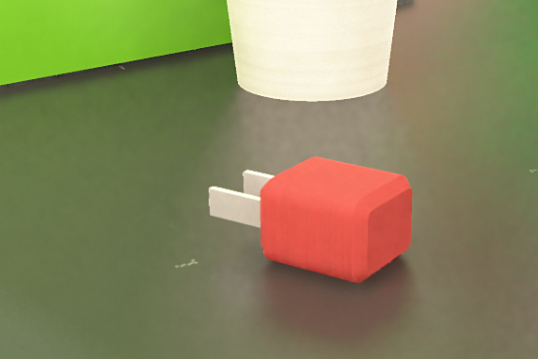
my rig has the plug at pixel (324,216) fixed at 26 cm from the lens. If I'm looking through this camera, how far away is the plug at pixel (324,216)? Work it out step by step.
Distance from the camera ≈ 26.0 cm (given)
There's nothing to calculate: the depth is 26.0 cm.
